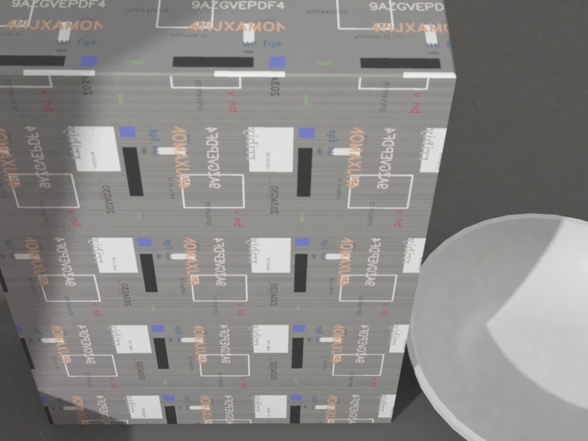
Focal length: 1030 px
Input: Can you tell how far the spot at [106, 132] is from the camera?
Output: About 33.6 centimetres.
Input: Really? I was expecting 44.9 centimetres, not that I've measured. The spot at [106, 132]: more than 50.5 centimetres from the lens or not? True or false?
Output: False
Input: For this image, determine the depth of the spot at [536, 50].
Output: Roughly 66.5 centimetres.
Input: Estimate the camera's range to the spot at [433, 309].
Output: Looks like 51.4 centimetres.
